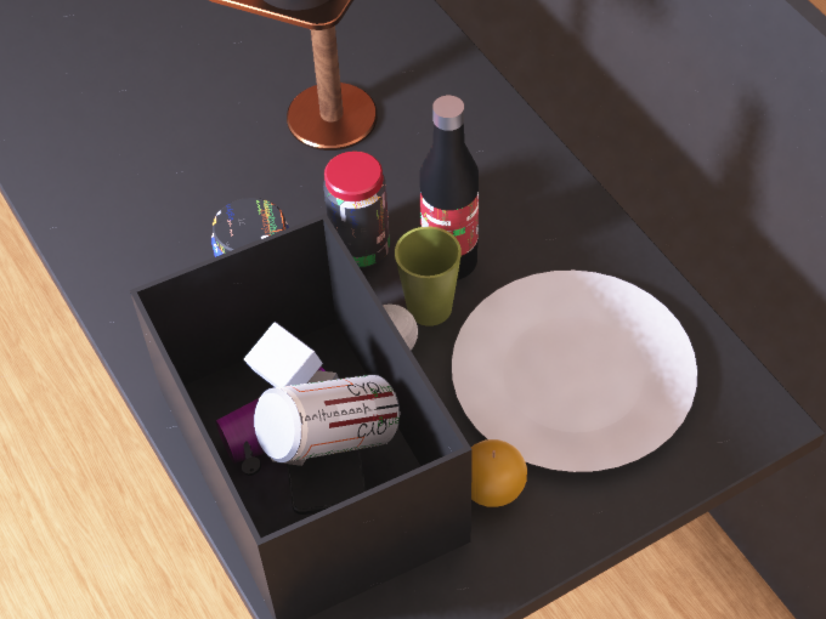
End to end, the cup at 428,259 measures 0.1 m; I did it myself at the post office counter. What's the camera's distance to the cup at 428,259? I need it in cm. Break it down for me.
Actual size = 10.0 cm (as stated)
Edge pixels: (428, 227), (428, 325)
Apparent size = 325 - 227 = 98 px
Focal length ≈ 1440 px
Depth = focal length × actual size / apparent size = 1440 × 10.0 / 98 = 146.9 cm
